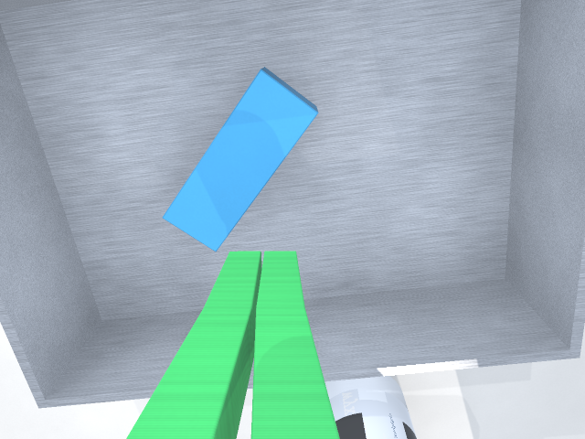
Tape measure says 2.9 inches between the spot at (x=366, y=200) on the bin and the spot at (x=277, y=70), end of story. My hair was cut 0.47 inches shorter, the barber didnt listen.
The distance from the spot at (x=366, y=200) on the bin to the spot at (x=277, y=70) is 2.9 inches.
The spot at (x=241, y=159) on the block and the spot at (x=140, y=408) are 7.1 inches apart.
